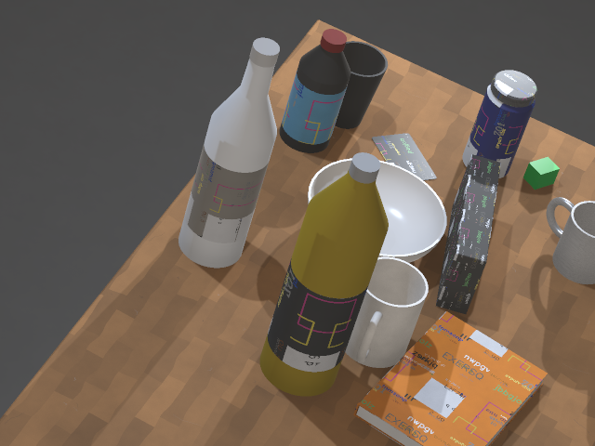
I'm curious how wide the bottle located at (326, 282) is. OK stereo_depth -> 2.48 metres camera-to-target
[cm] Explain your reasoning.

Depth = 248.0 cm, as given
Opposite edges: (290, 260), (367, 286)
Size in pixels = √((367 - 290)² + (286 - 260)²) = 81 px
Focal length ≈ 2330 px
Physical size = depth · size in pixels / focal length = 248.0 · 81 / 2330 = 8.6 cm
